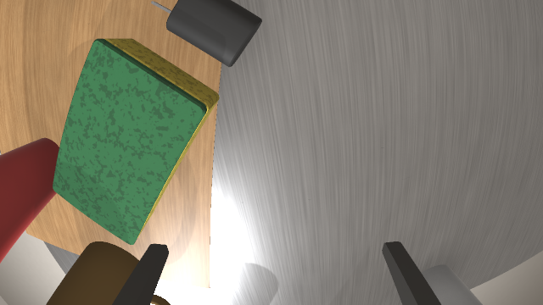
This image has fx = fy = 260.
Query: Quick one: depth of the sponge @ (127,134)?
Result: The scene depth at the sponge @ (127,134) is 12.1 centimetres.
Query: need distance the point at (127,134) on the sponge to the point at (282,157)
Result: The segment joining the point at (127,134) on the sponge and the point at (282,157) has a length of 9.5 centimetres.
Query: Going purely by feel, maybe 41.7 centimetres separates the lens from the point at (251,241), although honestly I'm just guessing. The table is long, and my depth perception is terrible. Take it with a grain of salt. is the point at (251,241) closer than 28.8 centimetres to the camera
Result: yes
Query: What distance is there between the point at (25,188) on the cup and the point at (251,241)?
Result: The distance from the point at (25,188) on the cup to the point at (251,241) is 17.4 centimetres.
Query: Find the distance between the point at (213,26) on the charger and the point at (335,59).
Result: The point at (213,26) on the charger and the point at (335,59) are 7.3 centimetres apart.
